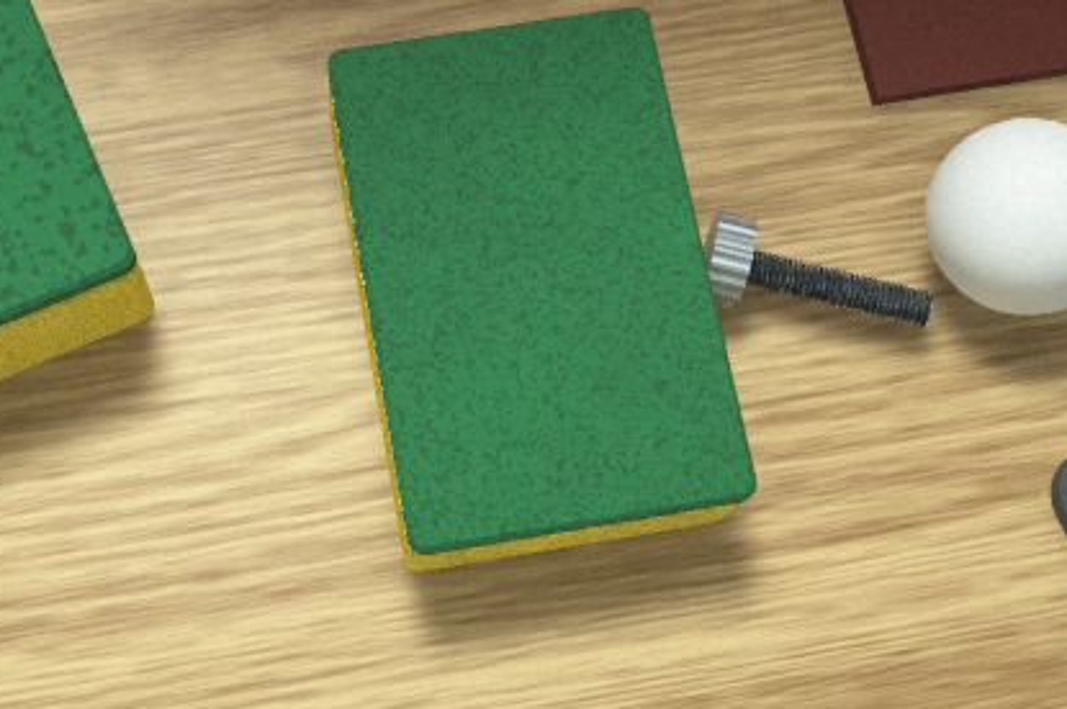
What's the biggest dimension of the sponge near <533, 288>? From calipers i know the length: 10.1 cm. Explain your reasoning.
Real size = 10.1 cm (from the question)
Answer: 10.1 cm
